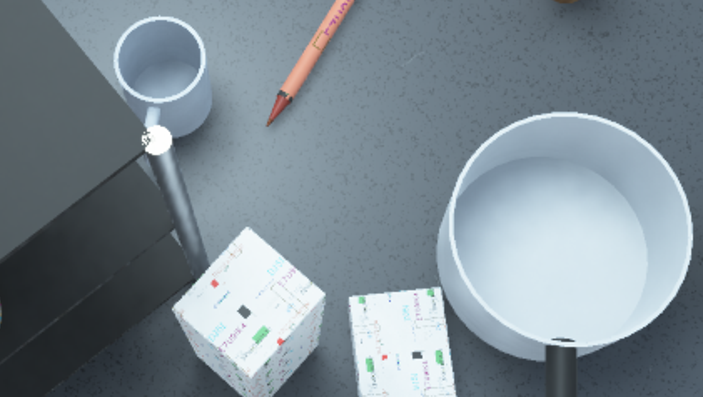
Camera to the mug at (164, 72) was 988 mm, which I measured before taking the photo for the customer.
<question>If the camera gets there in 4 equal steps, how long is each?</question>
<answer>247 mm</answer>
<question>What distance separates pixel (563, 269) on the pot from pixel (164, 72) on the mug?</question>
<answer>approx. 353 mm</answer>
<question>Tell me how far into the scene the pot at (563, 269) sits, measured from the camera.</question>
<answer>approx. 962 mm</answer>
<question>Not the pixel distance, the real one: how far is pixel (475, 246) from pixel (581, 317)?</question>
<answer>approx. 97 mm</answer>
